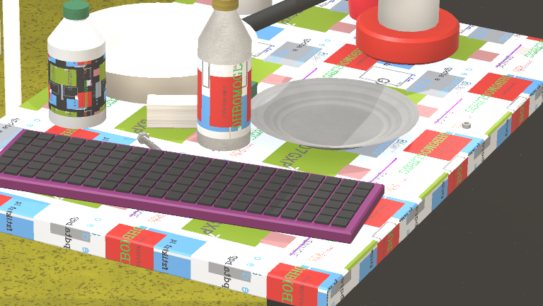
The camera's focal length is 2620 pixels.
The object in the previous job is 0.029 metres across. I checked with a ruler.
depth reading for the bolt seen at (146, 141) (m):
3
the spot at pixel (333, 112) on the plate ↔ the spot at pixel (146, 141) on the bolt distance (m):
0.24
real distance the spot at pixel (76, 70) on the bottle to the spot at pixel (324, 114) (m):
0.3
